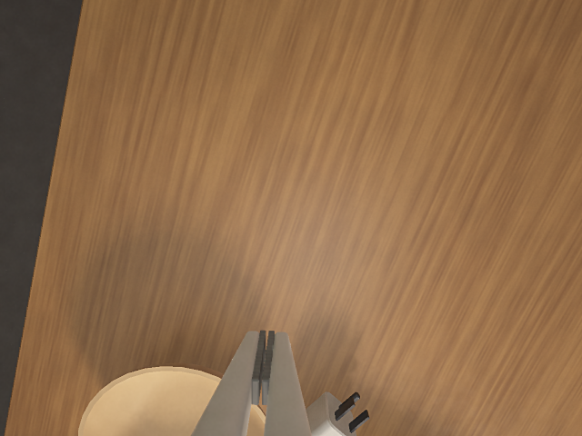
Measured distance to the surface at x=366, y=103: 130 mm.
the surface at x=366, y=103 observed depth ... 130 mm
